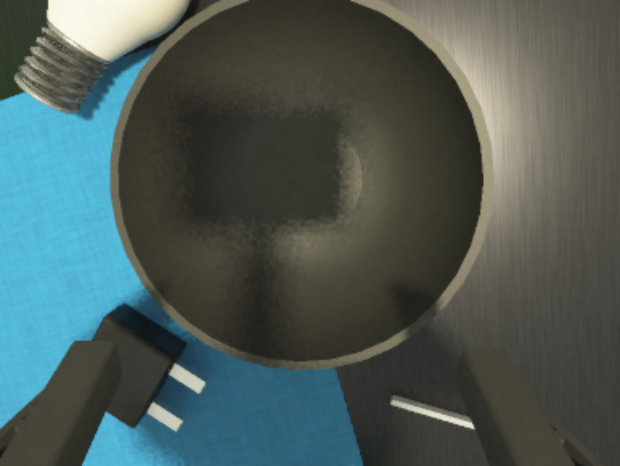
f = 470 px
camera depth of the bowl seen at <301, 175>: 0.193 meters
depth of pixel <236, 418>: 0.218 meters
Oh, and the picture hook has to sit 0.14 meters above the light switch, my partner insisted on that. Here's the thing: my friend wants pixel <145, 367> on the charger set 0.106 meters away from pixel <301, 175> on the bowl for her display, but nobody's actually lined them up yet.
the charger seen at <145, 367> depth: 0.197 meters
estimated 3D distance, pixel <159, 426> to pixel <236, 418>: 0.039 meters
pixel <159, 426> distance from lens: 0.223 meters
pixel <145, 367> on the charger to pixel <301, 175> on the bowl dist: 0.104 meters
